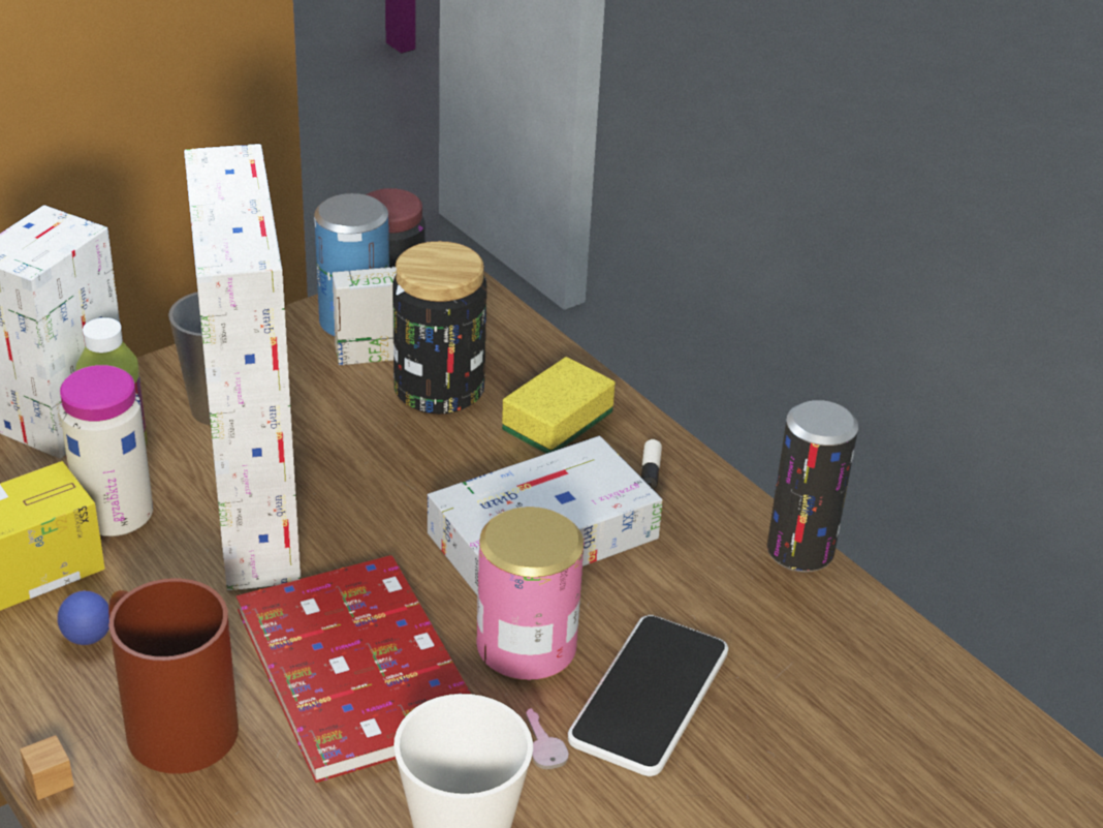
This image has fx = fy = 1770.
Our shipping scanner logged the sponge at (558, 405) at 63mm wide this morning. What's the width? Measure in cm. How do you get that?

Real size = 6.3 cm (given)
No estimate is needed, so the answer is 6.3 cm.
